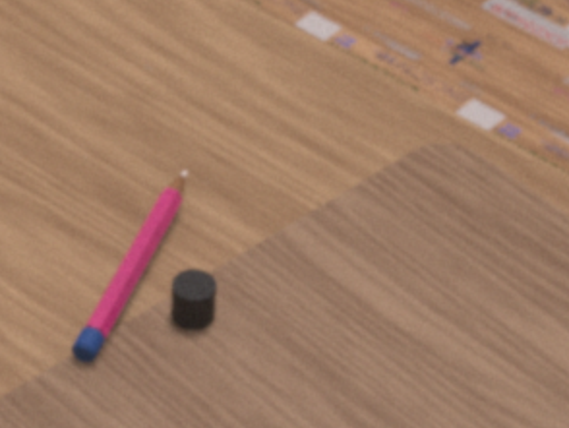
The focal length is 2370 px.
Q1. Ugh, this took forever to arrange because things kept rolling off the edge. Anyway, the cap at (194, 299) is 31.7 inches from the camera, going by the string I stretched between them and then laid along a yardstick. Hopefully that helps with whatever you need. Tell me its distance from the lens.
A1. 31.7 inches

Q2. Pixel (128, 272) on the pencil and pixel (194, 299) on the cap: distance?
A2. approximately 1.2 inches

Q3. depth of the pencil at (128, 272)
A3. approximately 32.4 inches

